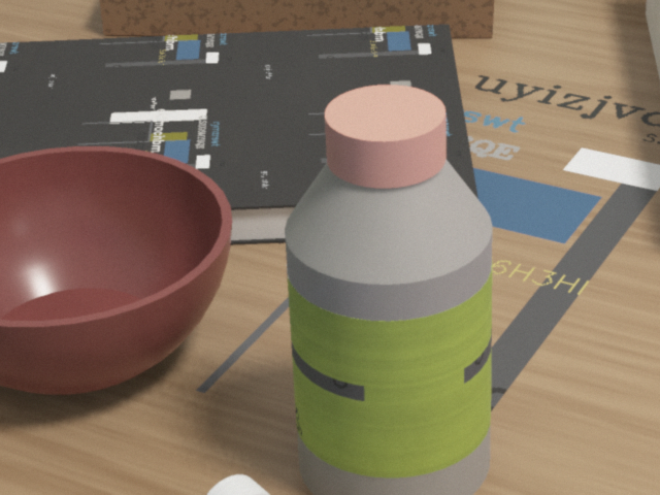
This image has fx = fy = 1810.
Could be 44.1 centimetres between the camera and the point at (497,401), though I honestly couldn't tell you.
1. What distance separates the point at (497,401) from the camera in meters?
0.526
